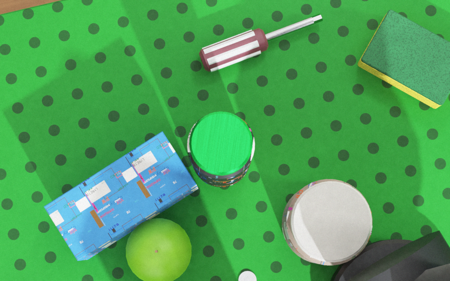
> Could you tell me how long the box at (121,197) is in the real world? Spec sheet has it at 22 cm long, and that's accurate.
22 cm, as you mentioned.
